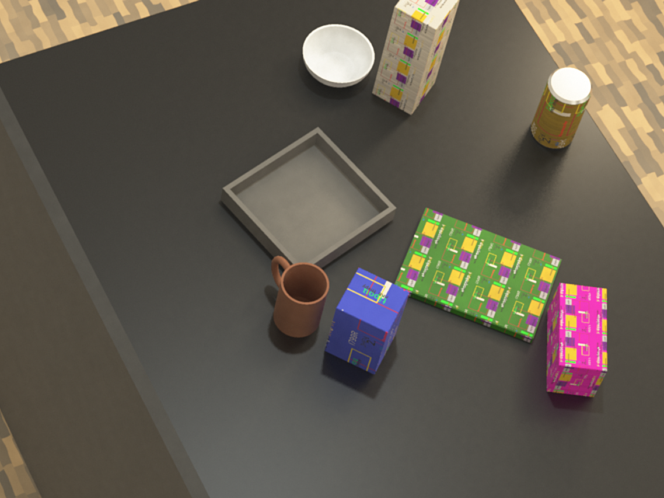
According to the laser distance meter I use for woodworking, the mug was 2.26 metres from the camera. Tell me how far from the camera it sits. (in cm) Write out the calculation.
Depth = 226.0 cm (your figure)
No estimate is needed, so the answer is 226.0 cm.
